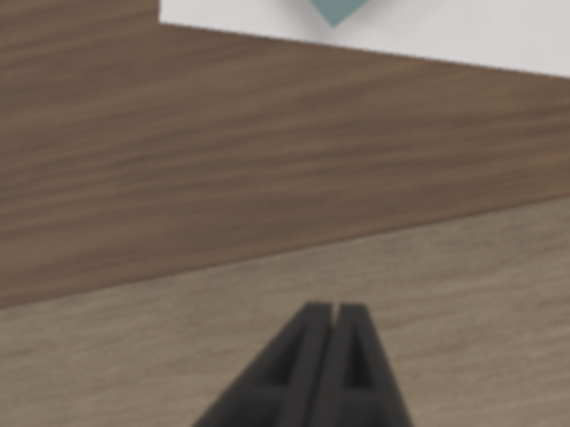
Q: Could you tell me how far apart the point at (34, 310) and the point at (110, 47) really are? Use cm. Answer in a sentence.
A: That's roughly 104.3 cm.
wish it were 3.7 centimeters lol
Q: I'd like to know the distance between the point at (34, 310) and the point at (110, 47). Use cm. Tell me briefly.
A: Looks like 104.3 cm.
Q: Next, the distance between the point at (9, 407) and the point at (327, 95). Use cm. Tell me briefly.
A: Estimated: 118.1 cm.
